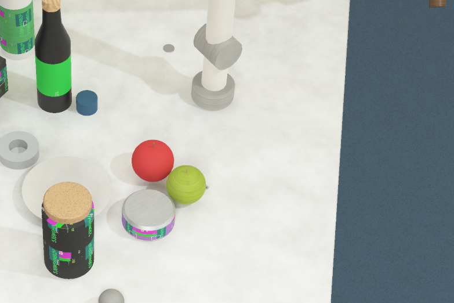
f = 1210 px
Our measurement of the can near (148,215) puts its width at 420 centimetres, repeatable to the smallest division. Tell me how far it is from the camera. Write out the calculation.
420 centimetres can't be right, so I'll go by the picture.
True size ≈ 8.3 cm
Edges: (122, 215), (174, 215)
Size in the image = 174 − 122 = 52 px
Depth = focal length × true size / size in the image = 1210 × 8.3 / 52 = 193.1 cm
